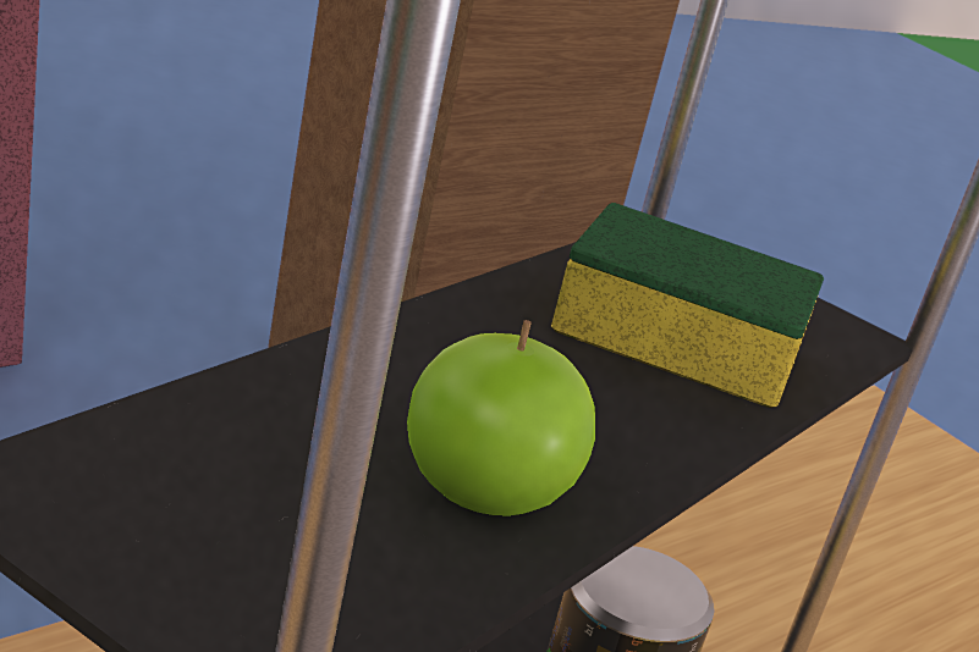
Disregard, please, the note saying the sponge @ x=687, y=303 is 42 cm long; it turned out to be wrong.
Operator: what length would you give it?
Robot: Roughly 10.3 cm.
